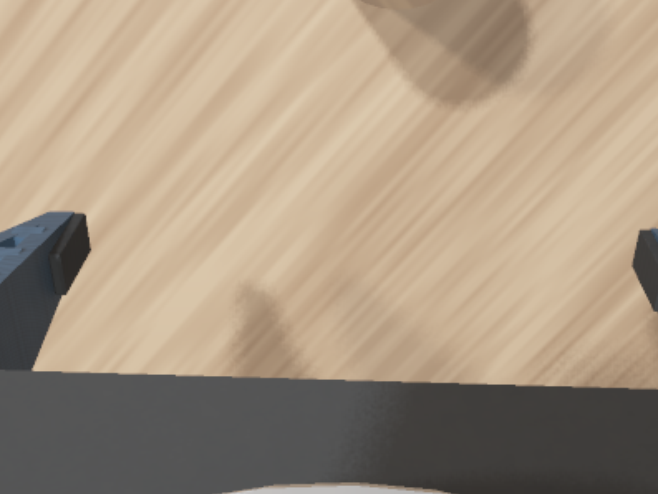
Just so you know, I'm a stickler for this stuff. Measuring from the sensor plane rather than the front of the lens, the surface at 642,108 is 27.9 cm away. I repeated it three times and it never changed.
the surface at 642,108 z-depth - 27.9 cm
